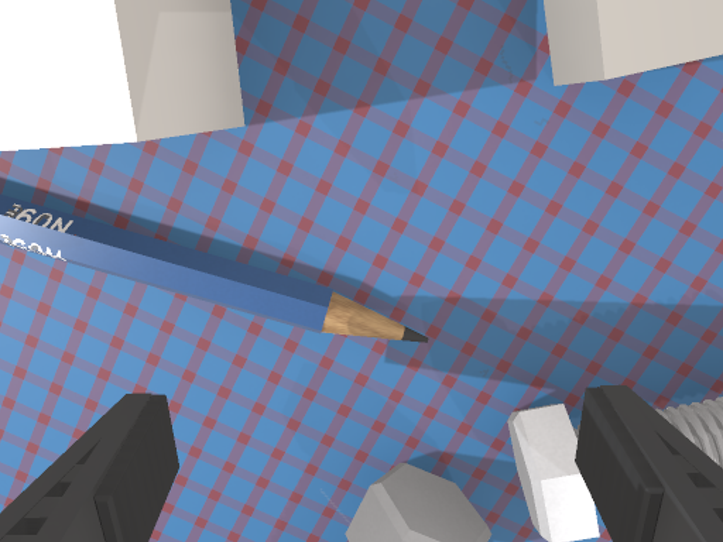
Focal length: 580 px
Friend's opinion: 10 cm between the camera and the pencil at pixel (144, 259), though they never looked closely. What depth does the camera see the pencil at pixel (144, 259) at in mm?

approximately 115 millimeters

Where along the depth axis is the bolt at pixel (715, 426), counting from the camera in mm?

approximately 113 millimeters

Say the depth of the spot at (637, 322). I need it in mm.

approximately 125 millimeters

